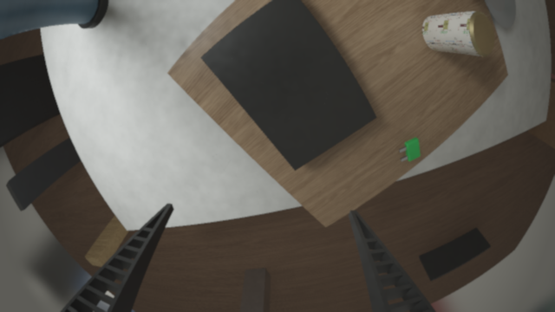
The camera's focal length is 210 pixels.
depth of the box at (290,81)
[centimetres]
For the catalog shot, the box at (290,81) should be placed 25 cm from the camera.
About 26.8 cm
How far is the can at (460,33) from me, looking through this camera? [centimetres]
About 16.8 cm
